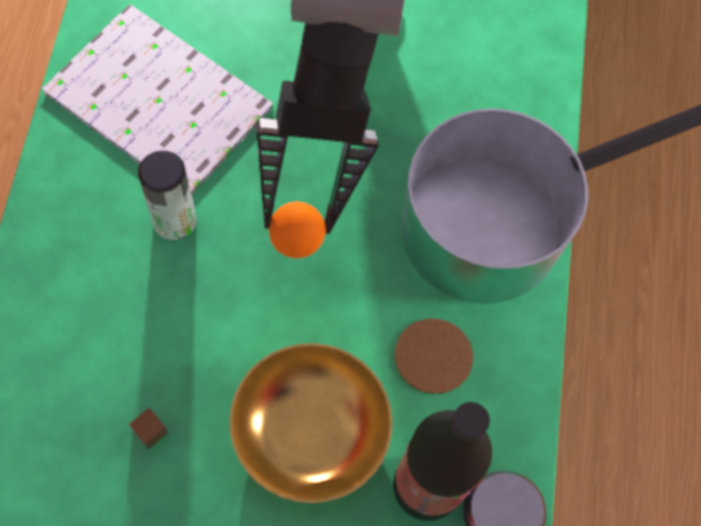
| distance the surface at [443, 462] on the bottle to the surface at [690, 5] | 64.3 in |
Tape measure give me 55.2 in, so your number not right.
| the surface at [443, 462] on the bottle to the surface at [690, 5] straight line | 55.2 in |
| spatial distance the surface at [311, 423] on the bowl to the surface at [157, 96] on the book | 15.9 in |
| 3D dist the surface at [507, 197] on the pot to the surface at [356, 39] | 13.6 in |
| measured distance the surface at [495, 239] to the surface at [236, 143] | 11.7 in |
